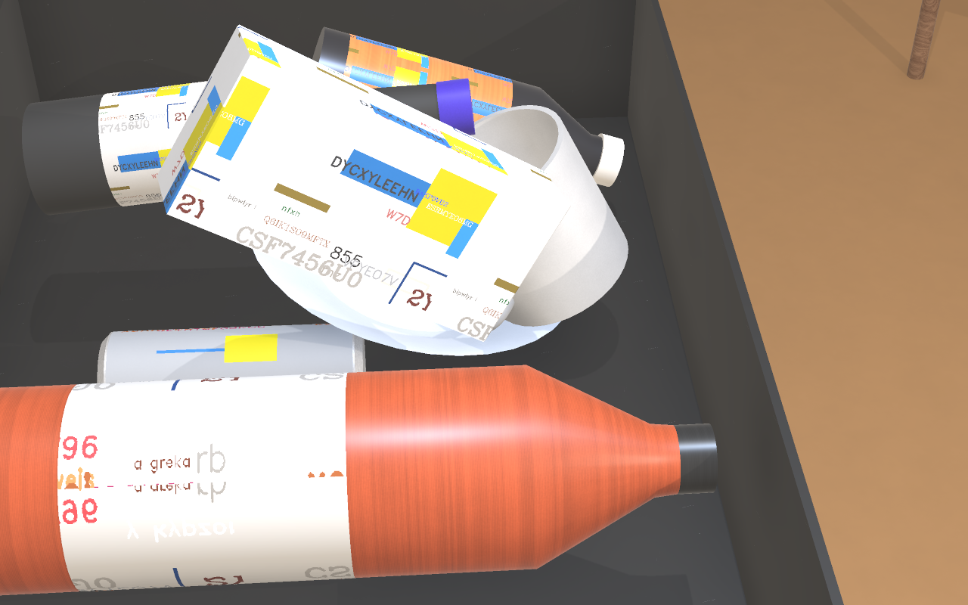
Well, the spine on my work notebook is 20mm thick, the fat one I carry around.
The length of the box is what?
About 173mm.
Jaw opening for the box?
About 87mm.
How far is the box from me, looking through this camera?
About 670mm.
